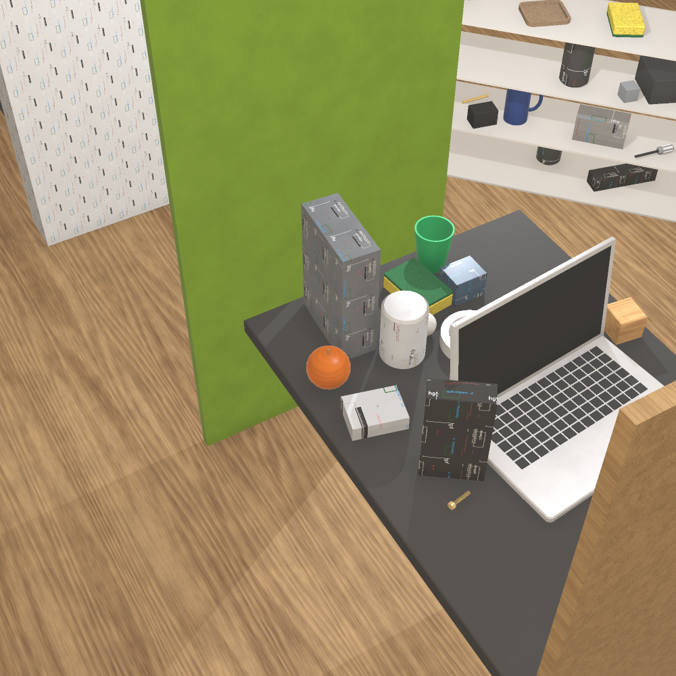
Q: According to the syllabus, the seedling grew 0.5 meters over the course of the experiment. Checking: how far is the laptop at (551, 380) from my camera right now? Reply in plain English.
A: About 1.7 meters.
